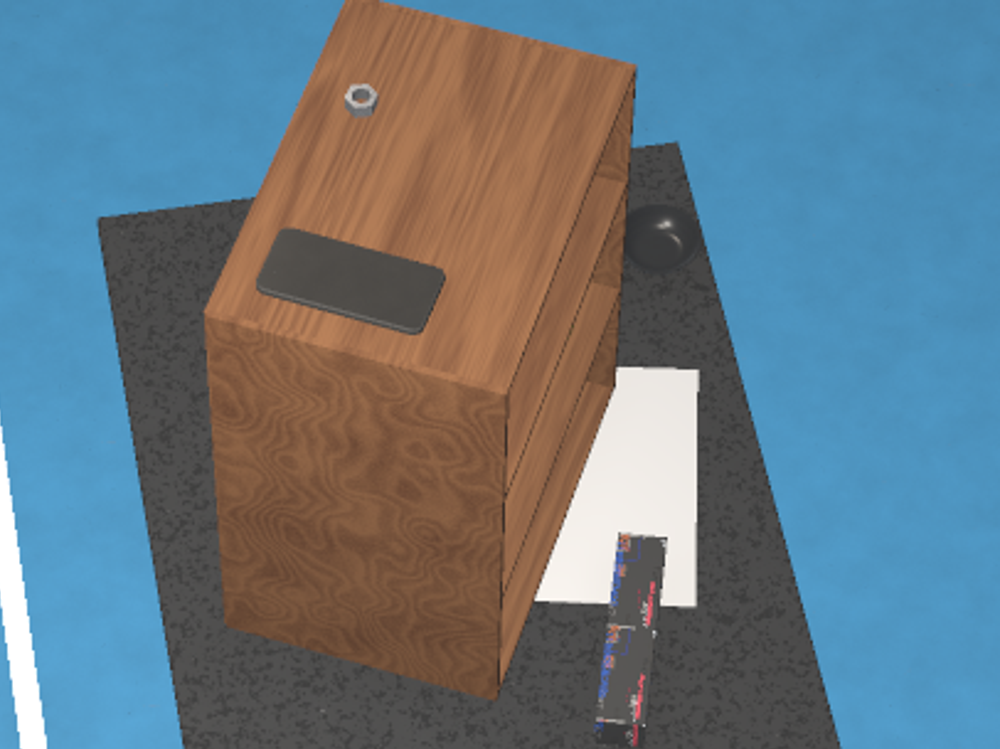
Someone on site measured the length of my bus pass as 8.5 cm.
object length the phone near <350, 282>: 15 cm
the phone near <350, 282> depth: 351 cm
